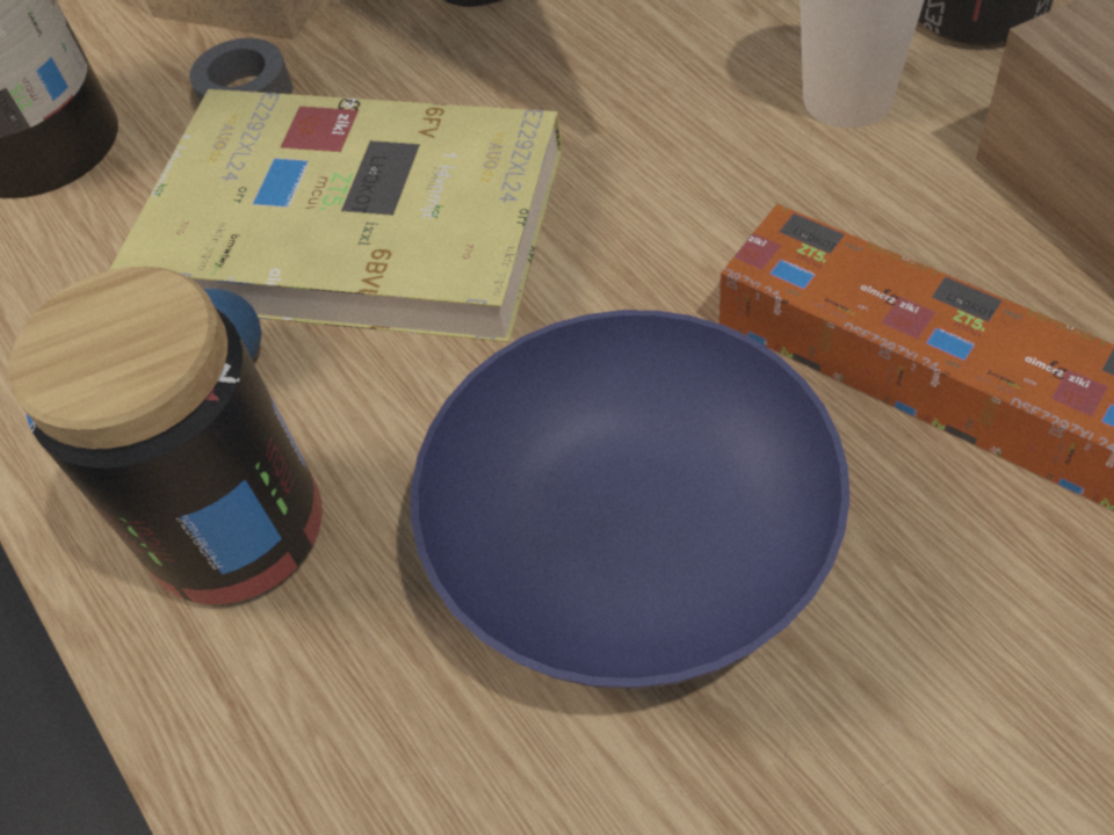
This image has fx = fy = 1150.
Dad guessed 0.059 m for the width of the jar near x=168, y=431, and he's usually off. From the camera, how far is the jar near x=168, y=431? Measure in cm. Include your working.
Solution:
Real size ~ 7.3 cm
Edges: (91, 504), (253, 365)
Apparent size = sqrt((253 - 91)**2 + (504 - 365)**2) = 213 px
Depth = focal length * real size / apparent size = 1150 * 7.3 / 213 = 39.4 cm
